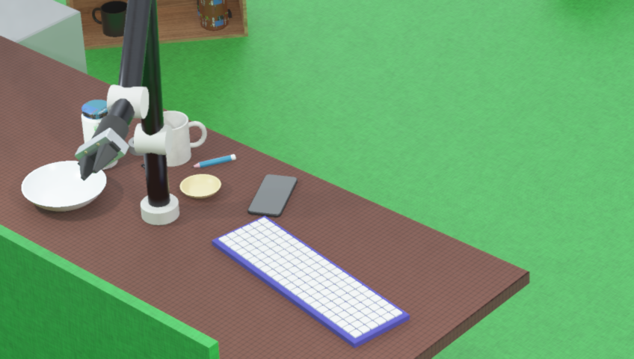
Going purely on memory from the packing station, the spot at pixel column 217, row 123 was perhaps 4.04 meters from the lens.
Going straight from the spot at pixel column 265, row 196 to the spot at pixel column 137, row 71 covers 0.49 meters.
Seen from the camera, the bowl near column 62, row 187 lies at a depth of 3.76 meters.
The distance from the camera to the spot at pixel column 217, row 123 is 5.31 meters.
